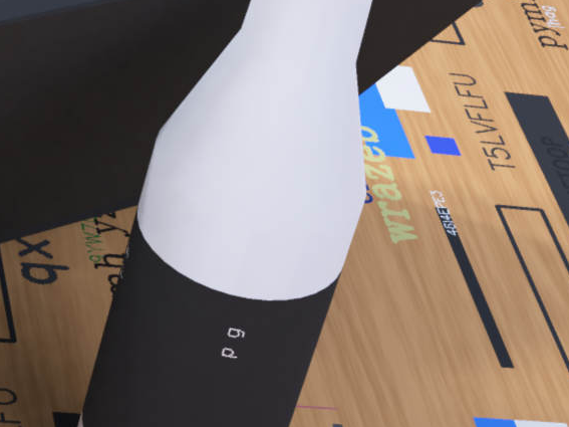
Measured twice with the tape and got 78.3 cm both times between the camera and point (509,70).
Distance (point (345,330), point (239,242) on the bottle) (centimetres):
15.9
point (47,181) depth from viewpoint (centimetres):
60.4
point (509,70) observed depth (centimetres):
78.3
